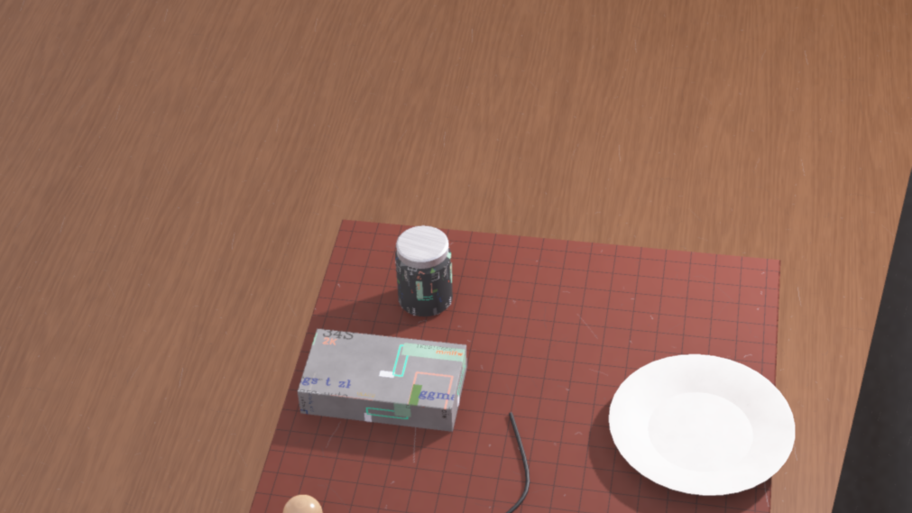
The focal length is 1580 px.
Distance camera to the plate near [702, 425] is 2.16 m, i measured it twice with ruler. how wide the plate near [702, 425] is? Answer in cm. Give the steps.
Distance from the camera: about 216.0 cm (given)
Endpoints: (609, 413), (794, 436)
Size in the image = sqrt((794 - 609)^2 + (436 - 413)^2) = 186 px
True size = distance from the camera * size in the image / focal length = 216.0 * 186 / 1580 = 25.4 cm
